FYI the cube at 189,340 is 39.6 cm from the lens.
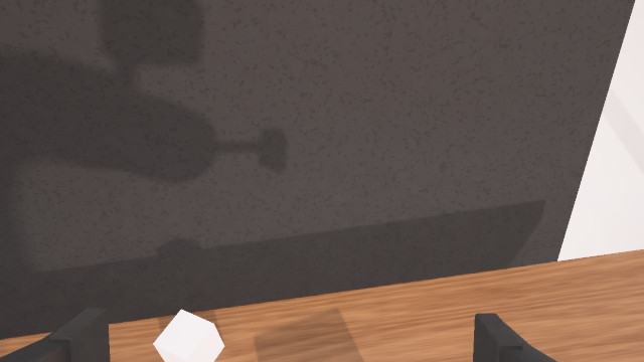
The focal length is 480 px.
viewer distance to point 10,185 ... 53.7 cm
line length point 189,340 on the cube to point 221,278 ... 27.4 cm
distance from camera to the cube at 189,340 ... 39.6 cm
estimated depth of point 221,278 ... 66.8 cm
